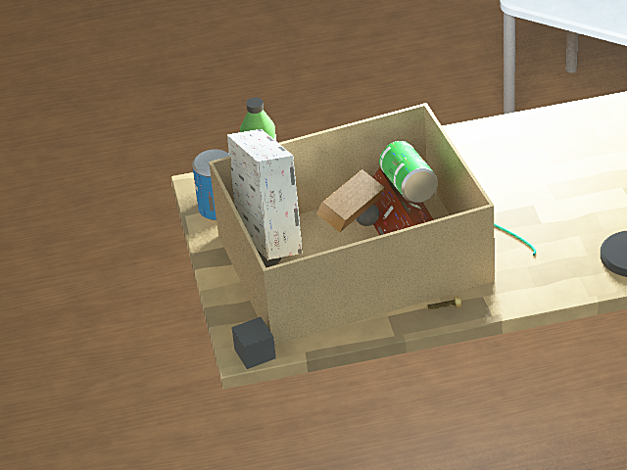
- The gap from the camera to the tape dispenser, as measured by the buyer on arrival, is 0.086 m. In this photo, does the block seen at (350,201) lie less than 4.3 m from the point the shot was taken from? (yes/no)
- Yes
